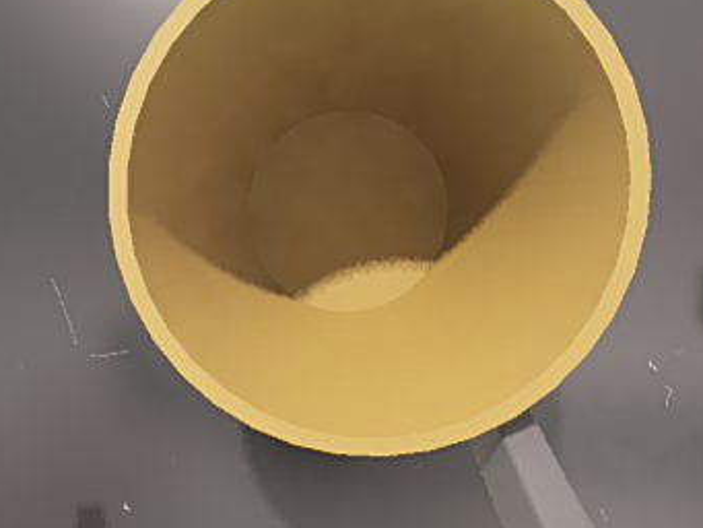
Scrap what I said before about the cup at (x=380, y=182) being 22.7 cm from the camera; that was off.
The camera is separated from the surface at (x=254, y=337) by 13.2 cm.
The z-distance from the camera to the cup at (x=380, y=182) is 17.7 cm.
